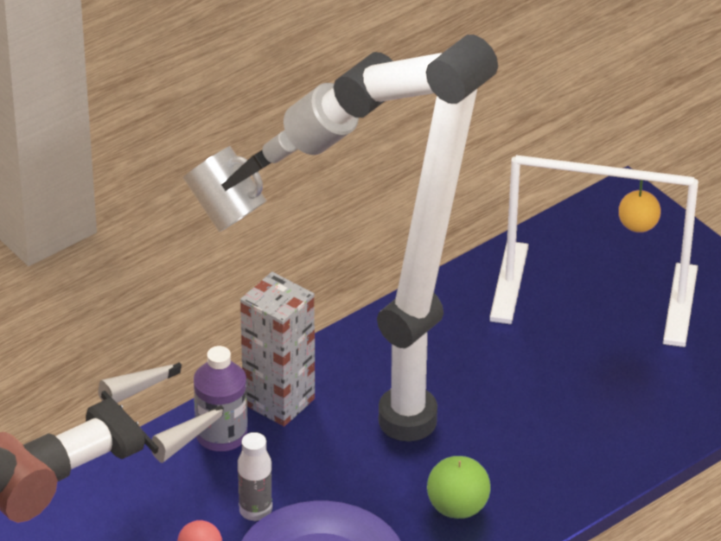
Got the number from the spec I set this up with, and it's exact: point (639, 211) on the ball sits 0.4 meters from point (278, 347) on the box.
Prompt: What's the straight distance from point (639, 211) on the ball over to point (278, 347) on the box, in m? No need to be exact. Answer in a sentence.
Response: In the real scene, point (639, 211) on the ball and point (278, 347) on the box are separated by 0.4 meters, point to point.

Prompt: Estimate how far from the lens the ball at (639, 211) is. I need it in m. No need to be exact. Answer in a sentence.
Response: The camera is separated from the ball at (639, 211) by 3.1 meters.

